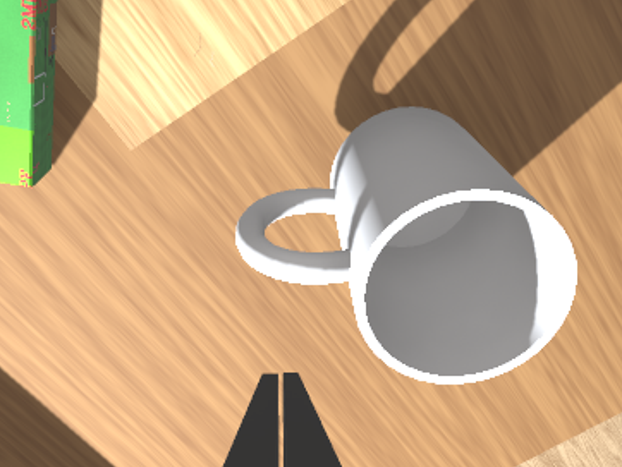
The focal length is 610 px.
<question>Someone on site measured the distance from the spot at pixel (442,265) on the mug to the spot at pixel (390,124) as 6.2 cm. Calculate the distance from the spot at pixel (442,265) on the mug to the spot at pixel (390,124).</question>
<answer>It comes to 6.2 cm.</answer>
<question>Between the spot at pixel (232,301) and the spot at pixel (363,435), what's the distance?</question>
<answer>Straight line: 10.5 cm.</answer>
